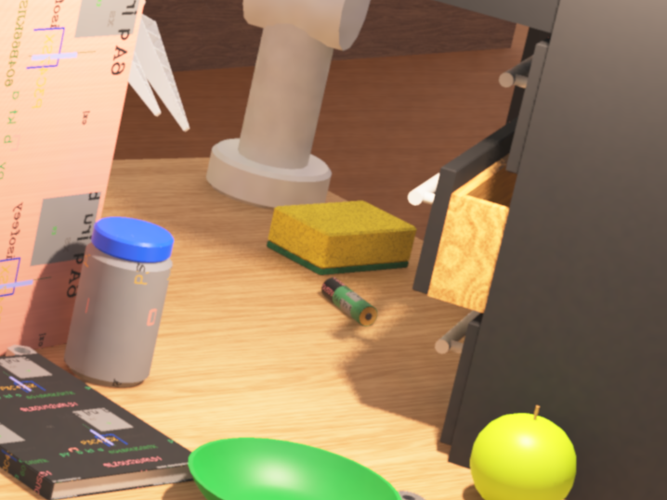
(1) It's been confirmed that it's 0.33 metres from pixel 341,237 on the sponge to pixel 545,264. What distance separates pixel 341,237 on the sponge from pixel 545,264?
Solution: 0.33 metres
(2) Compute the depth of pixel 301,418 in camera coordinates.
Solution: ~1.54 metres
